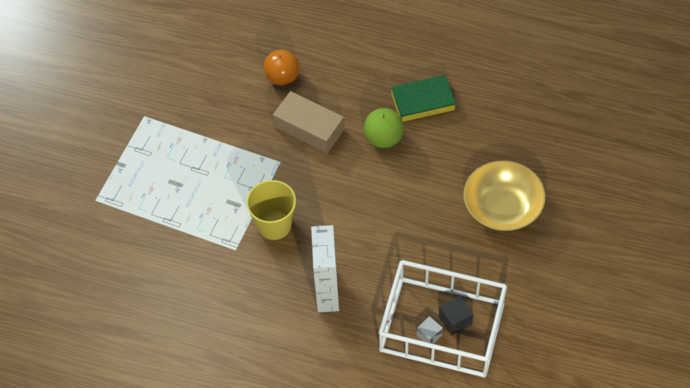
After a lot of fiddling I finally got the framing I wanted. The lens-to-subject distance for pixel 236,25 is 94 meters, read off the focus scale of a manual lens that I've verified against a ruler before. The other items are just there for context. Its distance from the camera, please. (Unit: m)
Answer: That 94 meters doesn't fit this picture. I'd estimate 2.86 meters.
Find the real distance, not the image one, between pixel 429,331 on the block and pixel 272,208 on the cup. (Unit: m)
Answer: about 0.4 meters
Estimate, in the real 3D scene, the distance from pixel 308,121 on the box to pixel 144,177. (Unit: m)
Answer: about 0.34 meters
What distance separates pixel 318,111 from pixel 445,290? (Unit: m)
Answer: about 0.44 meters
